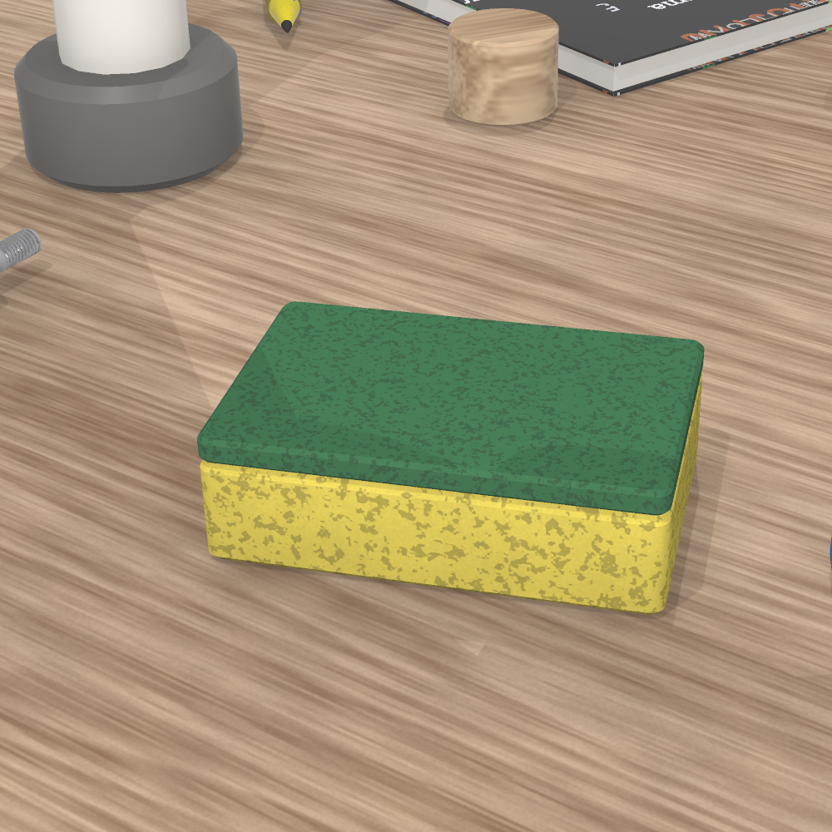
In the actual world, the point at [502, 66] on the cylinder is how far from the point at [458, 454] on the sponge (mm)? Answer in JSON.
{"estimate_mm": 254}
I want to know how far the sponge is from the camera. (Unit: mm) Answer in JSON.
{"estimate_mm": 364}
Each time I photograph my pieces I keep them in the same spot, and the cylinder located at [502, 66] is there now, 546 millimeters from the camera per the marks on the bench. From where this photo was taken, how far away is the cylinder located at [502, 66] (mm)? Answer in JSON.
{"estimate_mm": 546}
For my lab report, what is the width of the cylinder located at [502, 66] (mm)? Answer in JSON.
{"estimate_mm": 34}
